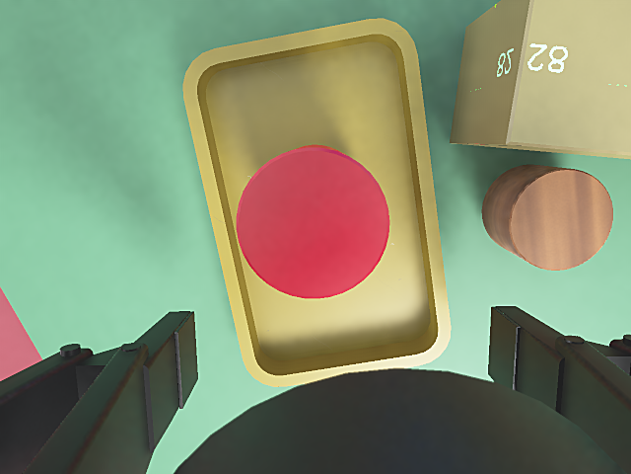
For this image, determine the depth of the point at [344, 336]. Its depth is about 191 millimetres.
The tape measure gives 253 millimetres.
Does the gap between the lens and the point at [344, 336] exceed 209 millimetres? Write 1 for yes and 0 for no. 1
